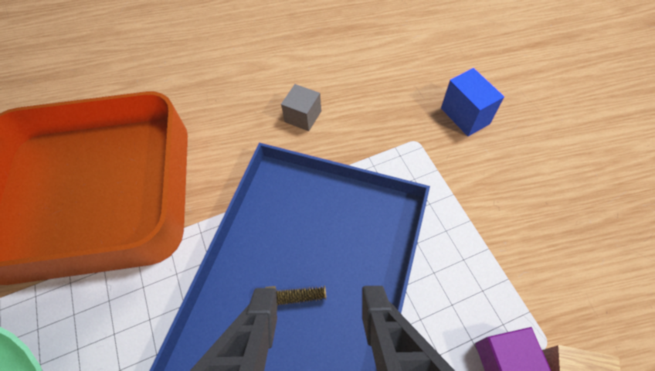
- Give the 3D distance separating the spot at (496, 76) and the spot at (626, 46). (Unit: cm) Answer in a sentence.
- It's about 16 centimetres.
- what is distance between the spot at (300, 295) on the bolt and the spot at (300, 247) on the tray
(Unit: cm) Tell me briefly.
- Around 5 centimetres.
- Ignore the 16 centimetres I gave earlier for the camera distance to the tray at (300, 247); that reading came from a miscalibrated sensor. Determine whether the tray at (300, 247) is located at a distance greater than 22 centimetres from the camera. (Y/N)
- Y
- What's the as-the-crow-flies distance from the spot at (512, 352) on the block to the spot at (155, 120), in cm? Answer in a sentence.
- I'd say 38 centimetres.
